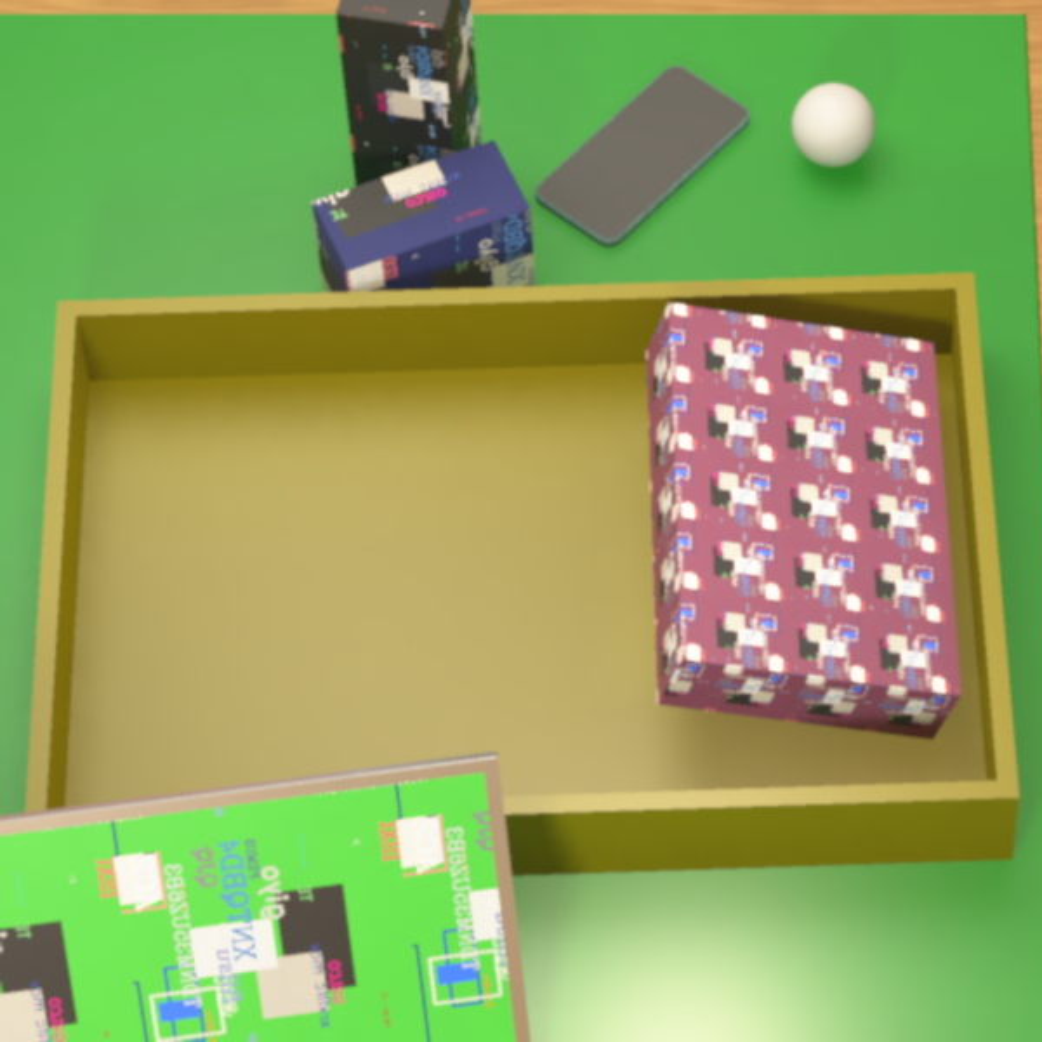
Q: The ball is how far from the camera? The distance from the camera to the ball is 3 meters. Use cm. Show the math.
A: Depth = 300.0 cm (your figure)
Answer: 300.0 cm
